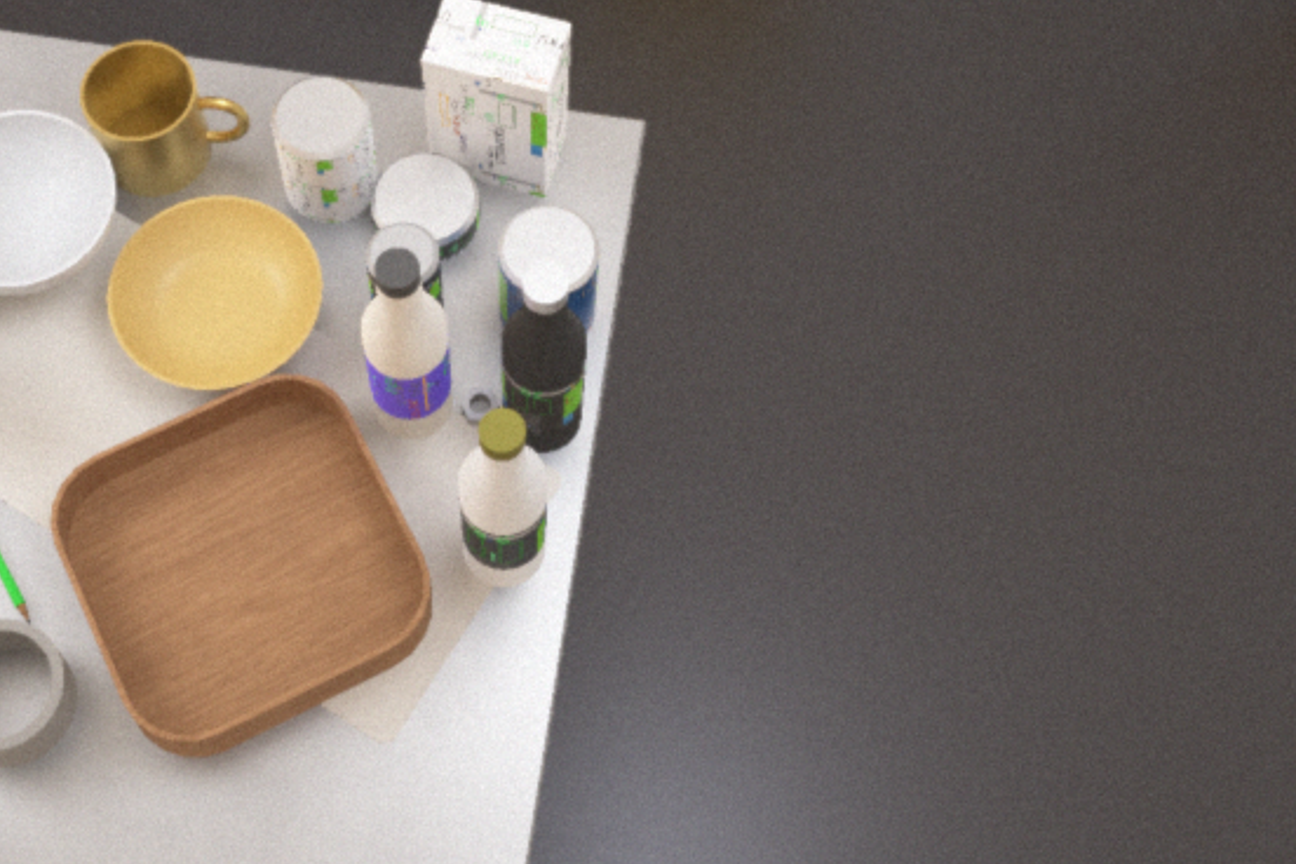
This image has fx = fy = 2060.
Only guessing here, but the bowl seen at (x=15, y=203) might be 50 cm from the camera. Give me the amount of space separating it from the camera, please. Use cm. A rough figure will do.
Approx. 163 cm.
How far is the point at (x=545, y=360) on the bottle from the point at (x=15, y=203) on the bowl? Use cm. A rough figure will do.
Approx. 49 cm.
